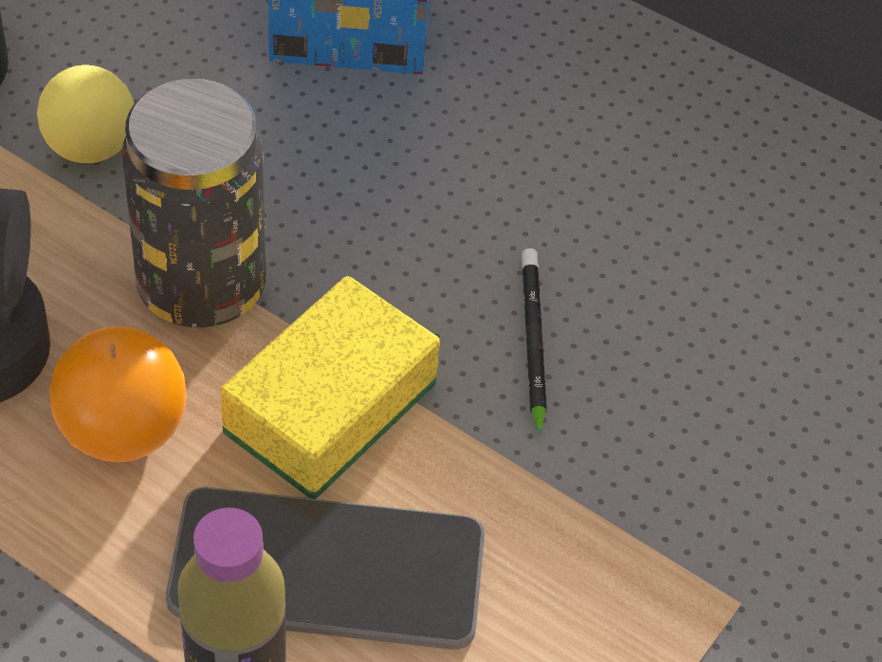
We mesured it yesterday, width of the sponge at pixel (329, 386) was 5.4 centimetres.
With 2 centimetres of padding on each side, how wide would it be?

9.4 centimetres

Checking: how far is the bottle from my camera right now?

64.6 centimetres

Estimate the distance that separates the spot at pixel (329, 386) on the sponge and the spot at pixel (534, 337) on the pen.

9.4 centimetres

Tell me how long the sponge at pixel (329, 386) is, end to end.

7.9 centimetres

